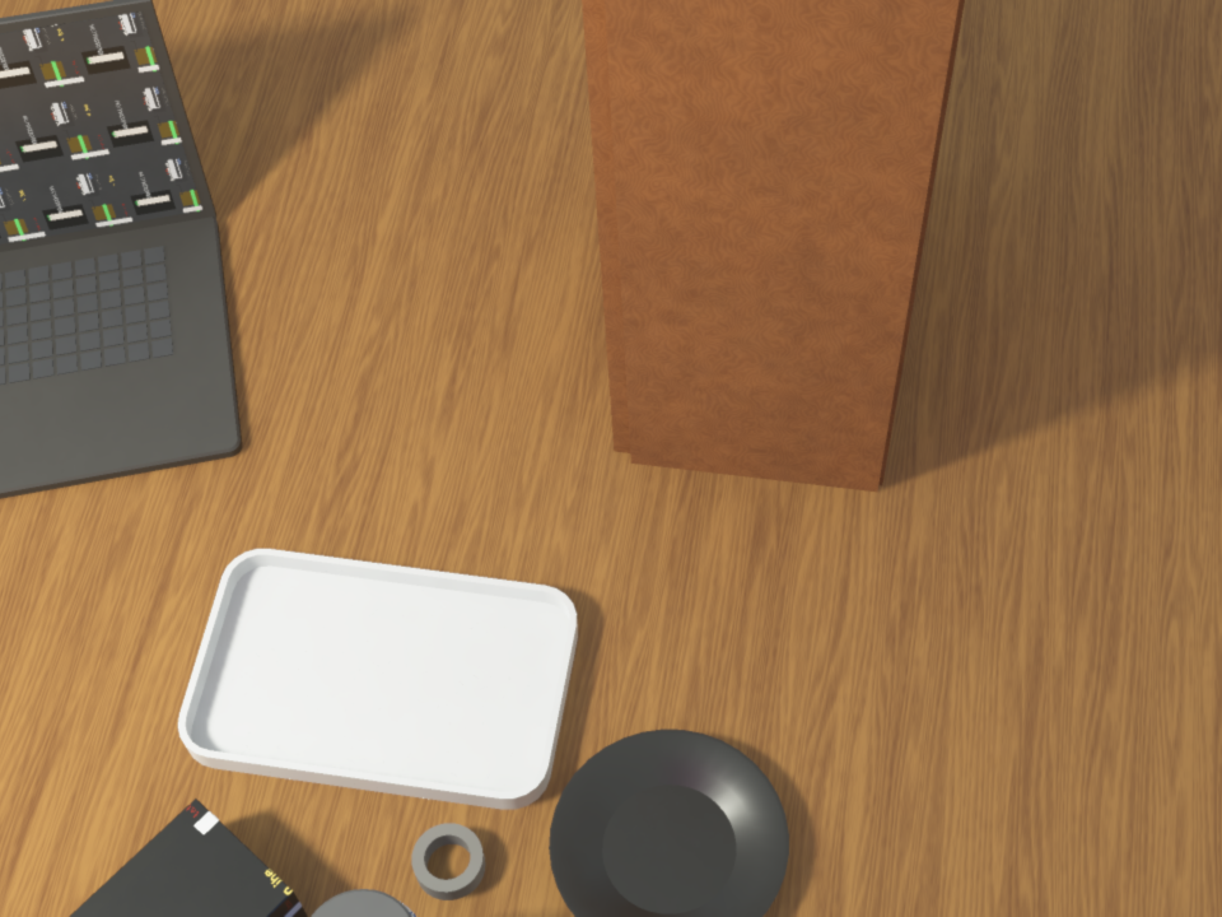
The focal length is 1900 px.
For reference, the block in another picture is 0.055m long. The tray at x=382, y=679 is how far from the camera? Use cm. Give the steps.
Real span ≈ 27.4 cm
Edge pixels: (198, 651), (564, 703)
Apparent span = √((564 − 198)² + (703 − 651)²) = 370 px
Distance from the camera = focal length × real span ÷ apparent span = 1900 × 27.4 ÷ 370 = 140.7 cm
